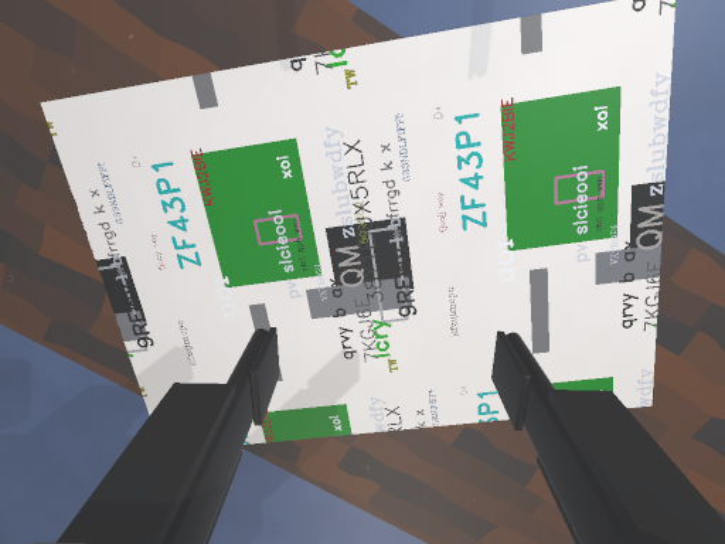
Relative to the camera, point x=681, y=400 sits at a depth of 24.7 cm.
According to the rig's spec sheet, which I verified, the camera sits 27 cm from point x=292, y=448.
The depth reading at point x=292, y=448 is 27 cm.
